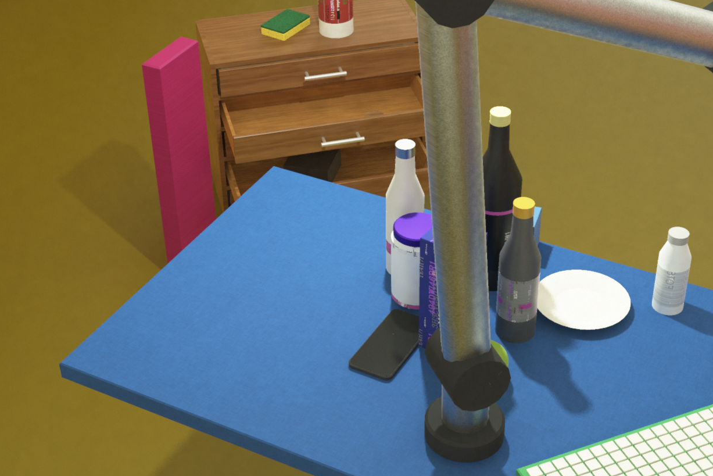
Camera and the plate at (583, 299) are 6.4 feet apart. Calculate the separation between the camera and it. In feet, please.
6.4
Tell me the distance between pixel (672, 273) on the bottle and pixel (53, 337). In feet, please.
5.3
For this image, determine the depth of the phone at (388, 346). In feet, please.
6.1
